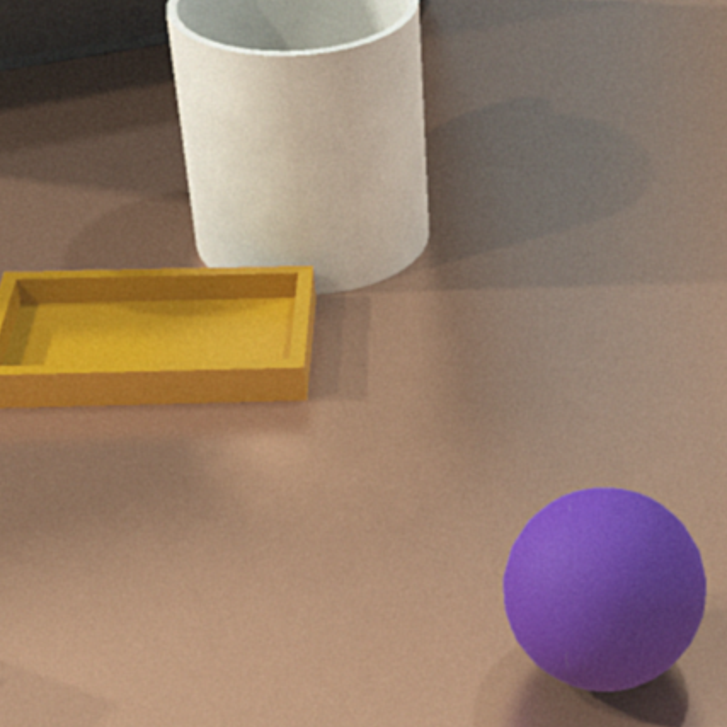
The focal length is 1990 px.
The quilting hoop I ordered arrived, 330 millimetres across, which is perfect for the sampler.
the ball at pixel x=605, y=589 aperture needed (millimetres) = 55
